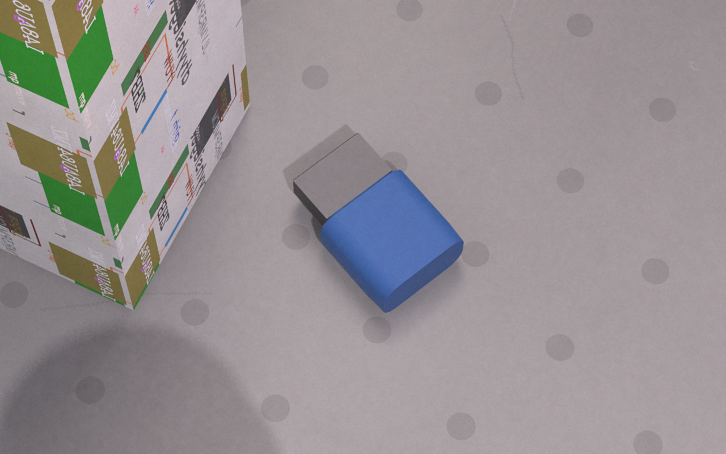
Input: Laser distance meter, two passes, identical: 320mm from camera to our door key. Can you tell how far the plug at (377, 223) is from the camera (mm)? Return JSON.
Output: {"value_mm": 491}
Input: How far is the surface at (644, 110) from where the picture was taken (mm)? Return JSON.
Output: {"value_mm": 521}
